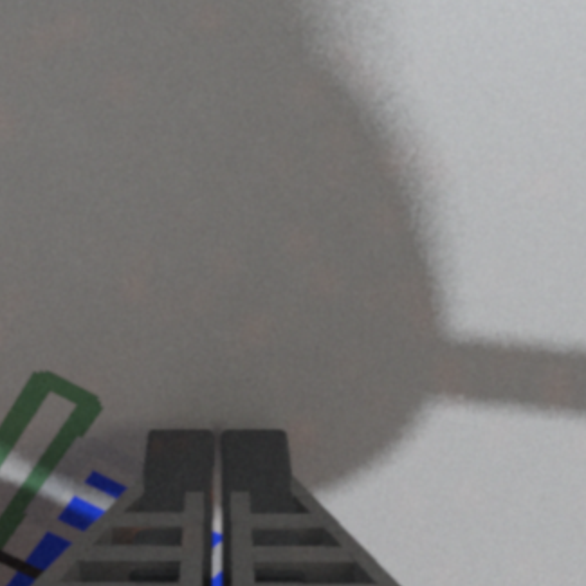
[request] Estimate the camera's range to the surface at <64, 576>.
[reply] ~3.8 inches
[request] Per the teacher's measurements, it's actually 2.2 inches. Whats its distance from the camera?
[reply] 2.2 inches
